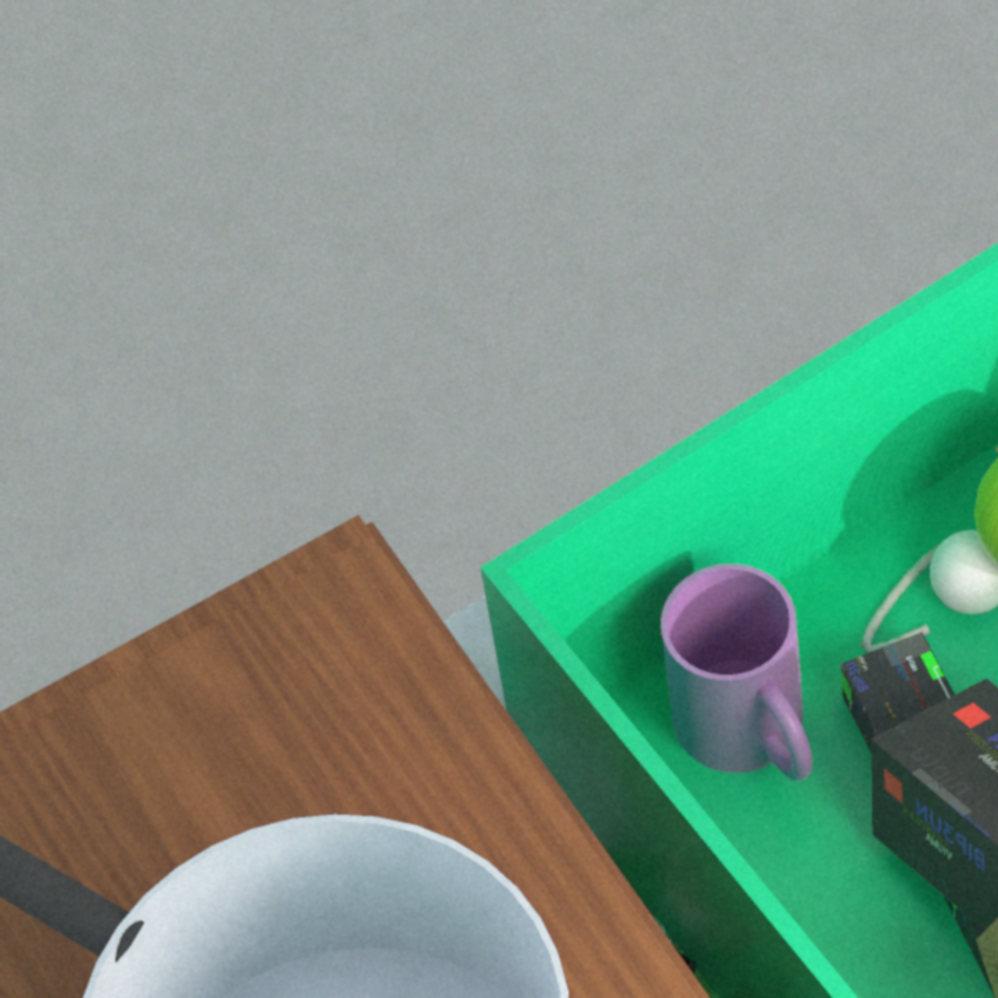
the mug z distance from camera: 2.45 metres
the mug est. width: 0.06 metres
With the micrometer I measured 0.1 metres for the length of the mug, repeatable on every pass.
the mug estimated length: 0.1 metres
